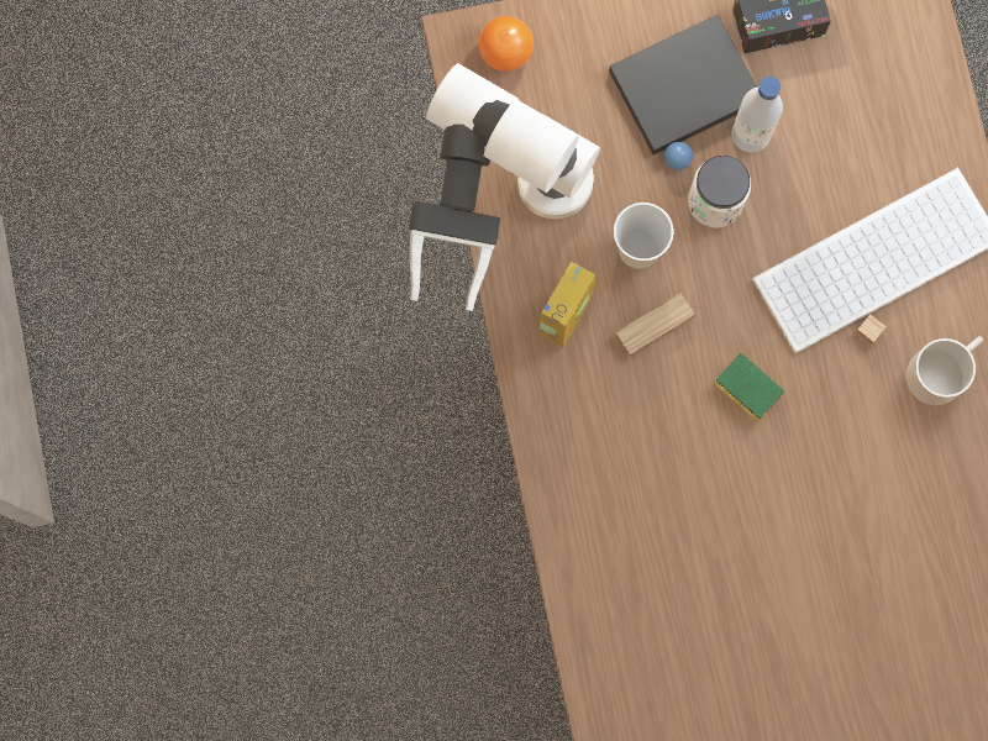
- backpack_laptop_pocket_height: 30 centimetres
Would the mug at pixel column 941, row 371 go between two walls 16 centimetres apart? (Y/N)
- Y
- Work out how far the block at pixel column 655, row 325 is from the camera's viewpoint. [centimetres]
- ~302 centimetres
